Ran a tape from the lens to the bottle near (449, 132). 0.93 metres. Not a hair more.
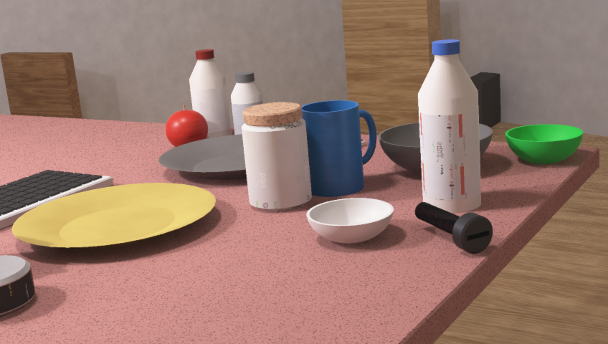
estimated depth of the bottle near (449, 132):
0.93 metres
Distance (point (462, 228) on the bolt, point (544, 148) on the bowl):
0.31 metres
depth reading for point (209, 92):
1.38 metres
